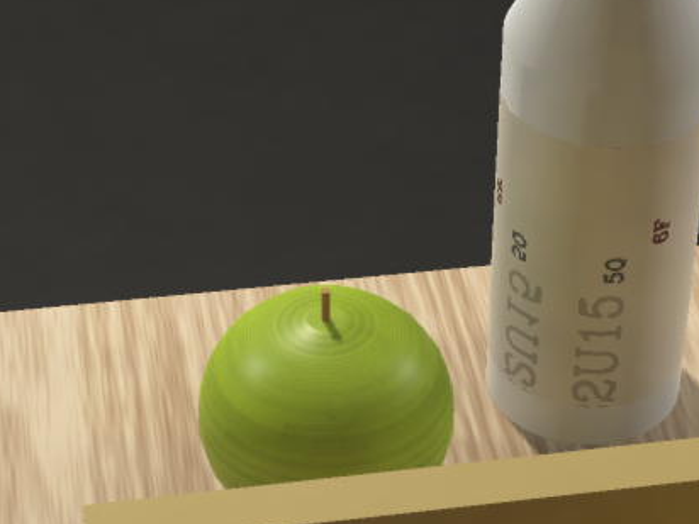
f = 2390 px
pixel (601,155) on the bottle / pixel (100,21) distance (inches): 57
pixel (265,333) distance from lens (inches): 26.1
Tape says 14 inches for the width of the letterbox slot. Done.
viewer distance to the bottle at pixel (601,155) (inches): 25.9
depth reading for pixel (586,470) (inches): 21.2
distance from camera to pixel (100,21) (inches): 81.3
